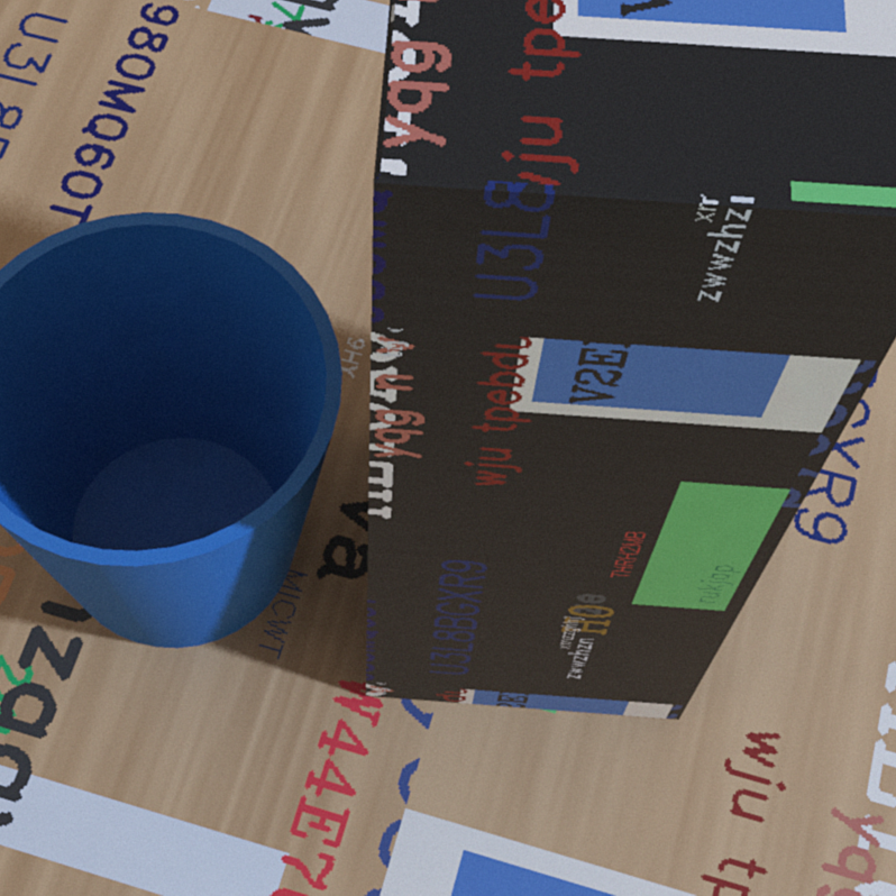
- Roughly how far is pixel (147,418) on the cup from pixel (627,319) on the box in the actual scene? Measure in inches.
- About 7.4 inches.
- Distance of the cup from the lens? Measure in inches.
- About 15.4 inches.
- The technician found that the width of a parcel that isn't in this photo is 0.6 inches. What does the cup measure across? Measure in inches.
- About 3.2 inches.
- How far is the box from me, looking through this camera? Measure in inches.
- About 8.8 inches.
